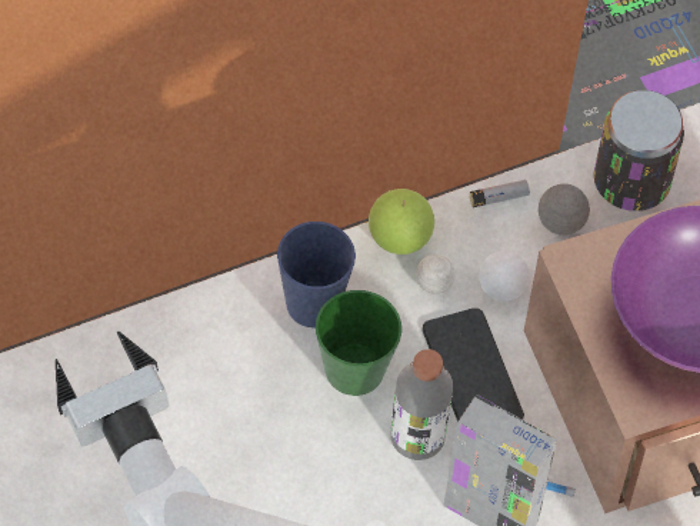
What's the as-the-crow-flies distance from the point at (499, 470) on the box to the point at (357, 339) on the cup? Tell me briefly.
Around 0.29 m, point to point.
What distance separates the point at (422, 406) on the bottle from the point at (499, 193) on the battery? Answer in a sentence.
My estimate is 0.35 m.
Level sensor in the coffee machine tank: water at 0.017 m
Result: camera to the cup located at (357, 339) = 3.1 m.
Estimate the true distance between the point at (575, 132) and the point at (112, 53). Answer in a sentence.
It comes to 0.86 m.
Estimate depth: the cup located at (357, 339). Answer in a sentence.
It's 3.1 m away.
